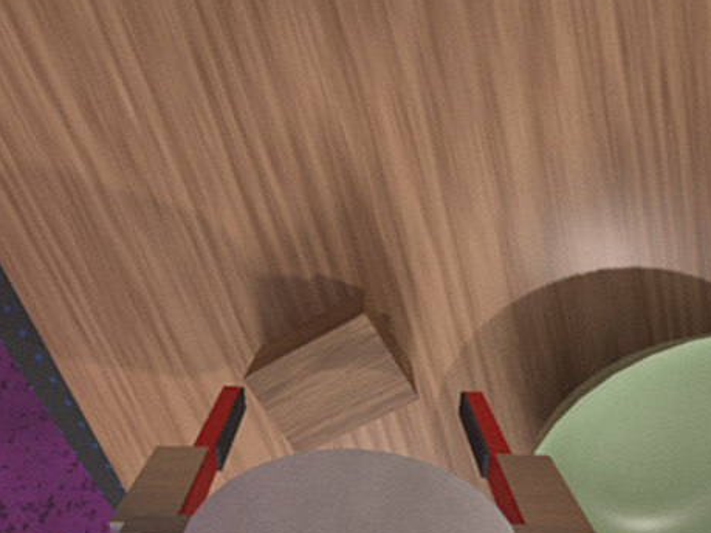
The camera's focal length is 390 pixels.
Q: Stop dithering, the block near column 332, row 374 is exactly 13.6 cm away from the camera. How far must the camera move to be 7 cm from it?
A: 6.6 cm.
